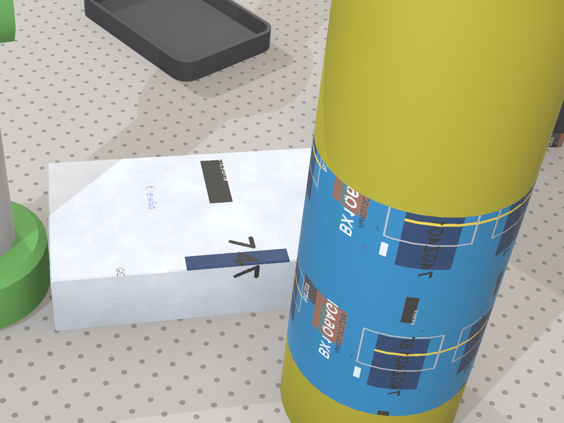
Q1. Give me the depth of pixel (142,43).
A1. 66.9 centimeters.

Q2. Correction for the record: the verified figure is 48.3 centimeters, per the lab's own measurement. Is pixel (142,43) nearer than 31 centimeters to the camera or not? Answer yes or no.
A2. No.

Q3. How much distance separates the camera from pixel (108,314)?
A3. 33.9 centimeters.

